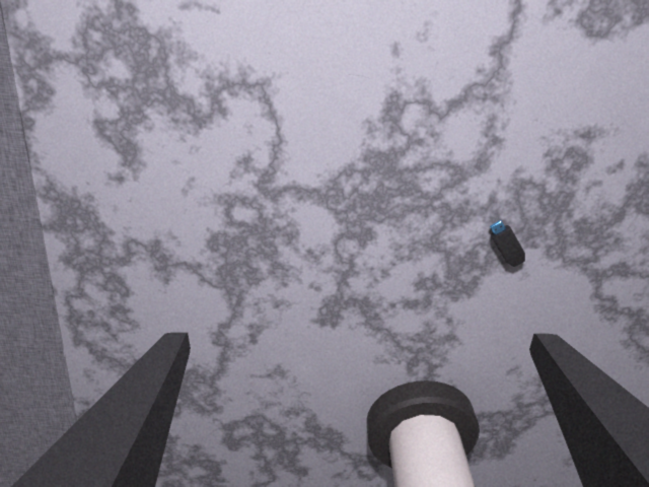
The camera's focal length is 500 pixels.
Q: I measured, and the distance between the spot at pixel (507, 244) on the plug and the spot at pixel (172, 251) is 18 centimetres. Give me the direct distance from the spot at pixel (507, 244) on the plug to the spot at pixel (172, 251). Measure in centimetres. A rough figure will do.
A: 18 centimetres
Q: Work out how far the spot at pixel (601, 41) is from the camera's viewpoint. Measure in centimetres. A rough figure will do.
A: about 22 centimetres
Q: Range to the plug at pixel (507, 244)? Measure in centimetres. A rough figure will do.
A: about 27 centimetres
